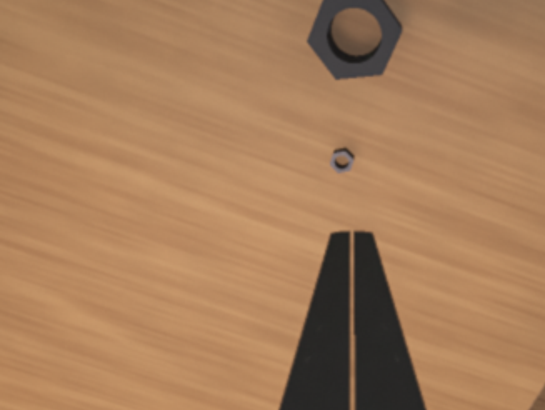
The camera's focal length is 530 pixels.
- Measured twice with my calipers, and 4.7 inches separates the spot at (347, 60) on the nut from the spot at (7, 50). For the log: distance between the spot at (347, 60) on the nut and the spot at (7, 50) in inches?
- 4.7 inches.
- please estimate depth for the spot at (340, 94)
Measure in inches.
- 7 inches.
